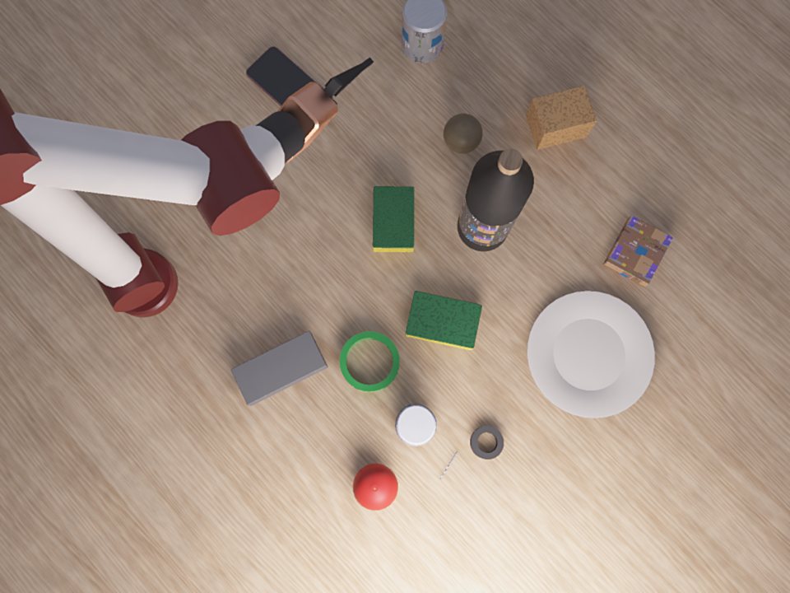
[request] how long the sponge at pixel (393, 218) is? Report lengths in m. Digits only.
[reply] 0.111
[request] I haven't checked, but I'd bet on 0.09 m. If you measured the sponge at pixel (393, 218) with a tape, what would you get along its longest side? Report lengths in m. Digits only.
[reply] 0.111
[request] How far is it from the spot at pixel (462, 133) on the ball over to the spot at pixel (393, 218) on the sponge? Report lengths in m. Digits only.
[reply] 0.18
